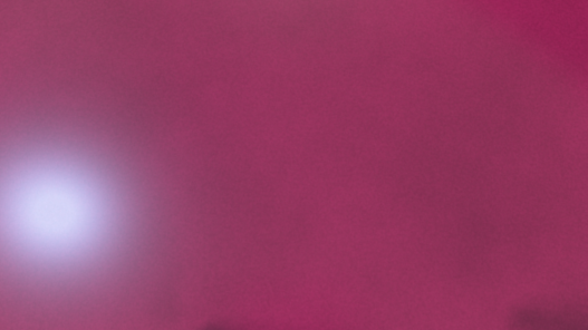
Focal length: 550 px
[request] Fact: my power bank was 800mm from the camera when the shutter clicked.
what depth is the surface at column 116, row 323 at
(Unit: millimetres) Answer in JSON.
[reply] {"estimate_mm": 120}
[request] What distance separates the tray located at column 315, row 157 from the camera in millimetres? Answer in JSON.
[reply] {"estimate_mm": 132}
